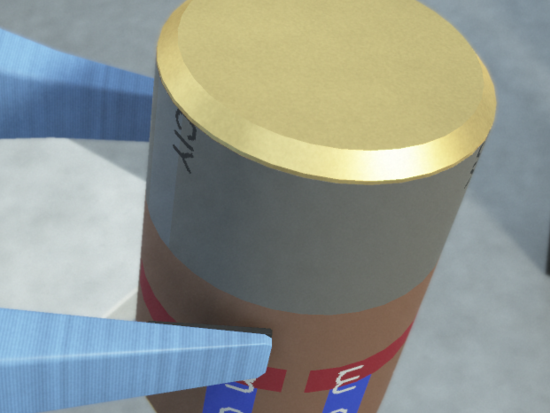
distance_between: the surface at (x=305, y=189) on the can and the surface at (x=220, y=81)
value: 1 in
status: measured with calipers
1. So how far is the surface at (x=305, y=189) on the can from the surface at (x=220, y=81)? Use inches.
1 in
